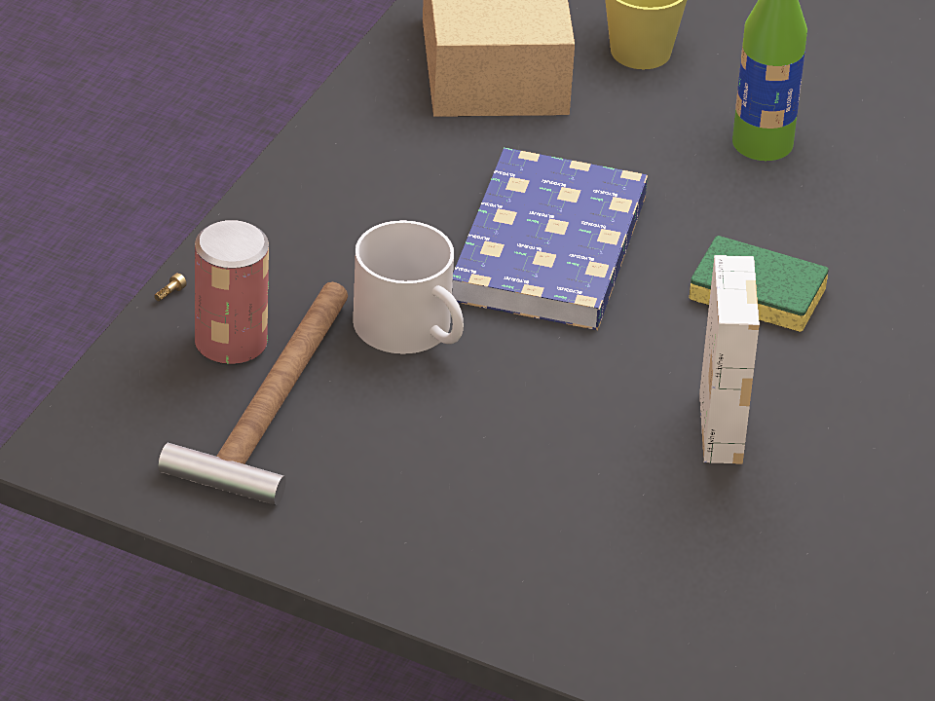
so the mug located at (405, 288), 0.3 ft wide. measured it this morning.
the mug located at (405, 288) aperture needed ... 0.3 ft
